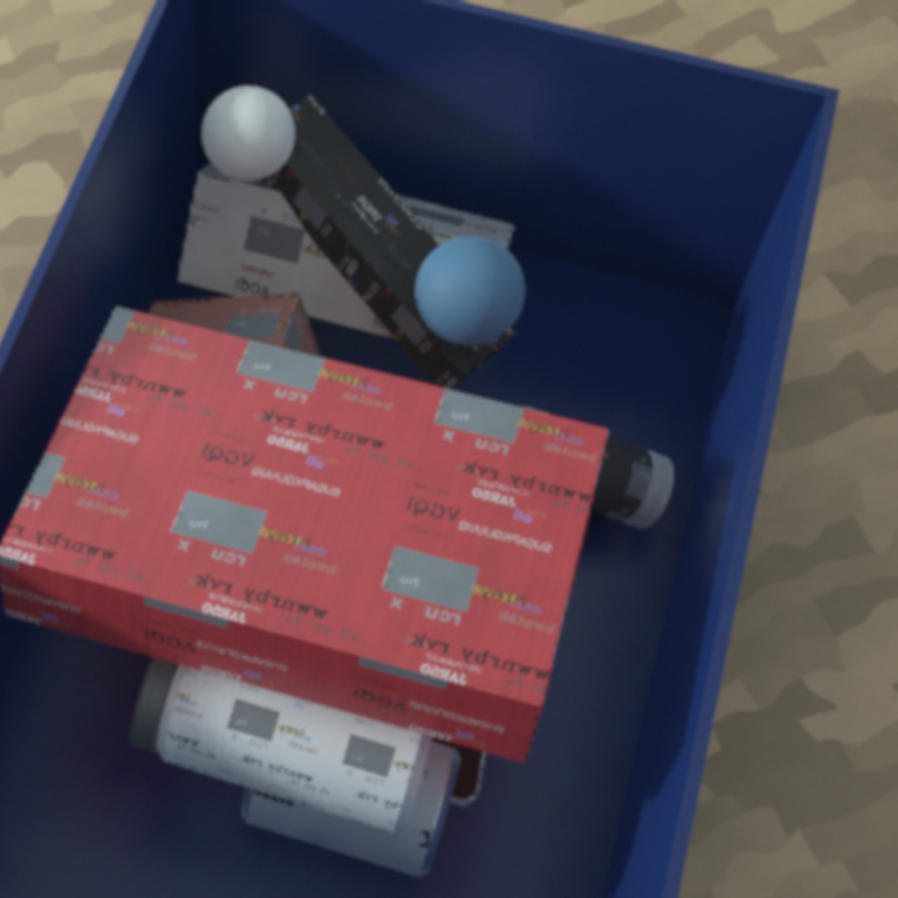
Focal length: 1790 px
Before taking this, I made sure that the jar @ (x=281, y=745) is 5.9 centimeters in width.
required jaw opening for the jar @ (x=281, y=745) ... 5.9 centimeters
